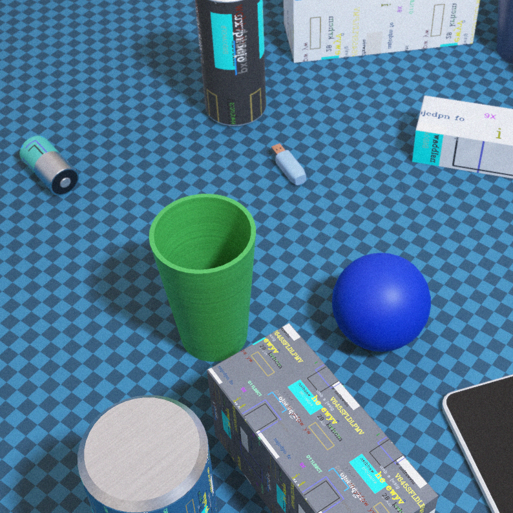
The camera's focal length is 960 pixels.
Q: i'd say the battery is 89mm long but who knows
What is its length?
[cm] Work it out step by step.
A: Distance ≈ 77.1 cm
Opposite edges: (26, 140), (71, 189)
Apparent span = √((71 − 26)² + (189 − 140)²) = 67 px
Actual span = distance × apparent span ÷ focal length = 77.1 × 67 ÷ 960 = 5.4 cm
